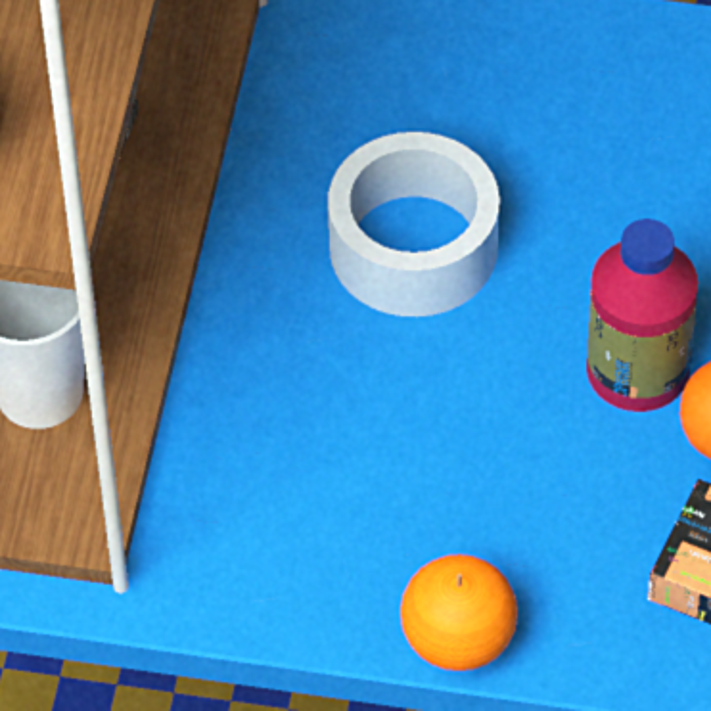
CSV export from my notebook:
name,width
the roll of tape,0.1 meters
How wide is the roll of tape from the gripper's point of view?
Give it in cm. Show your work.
True span ≈ 10.0 cm (your figure)
Answer: 10.0 cm
